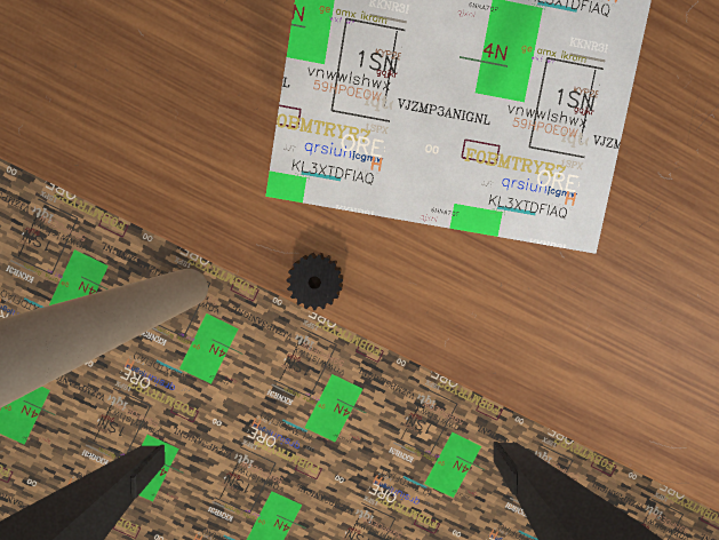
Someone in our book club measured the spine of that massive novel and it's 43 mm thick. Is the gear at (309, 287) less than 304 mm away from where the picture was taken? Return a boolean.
true

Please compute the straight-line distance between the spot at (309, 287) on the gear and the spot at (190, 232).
82 mm

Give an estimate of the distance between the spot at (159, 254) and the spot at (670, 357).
957 mm

